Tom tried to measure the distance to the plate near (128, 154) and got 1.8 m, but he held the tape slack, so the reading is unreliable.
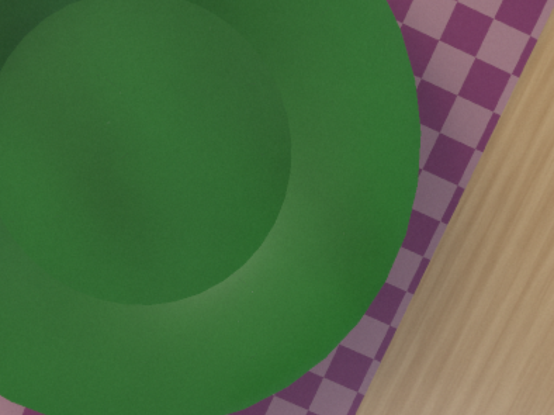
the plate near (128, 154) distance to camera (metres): 0.17
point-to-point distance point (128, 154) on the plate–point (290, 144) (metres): 0.052
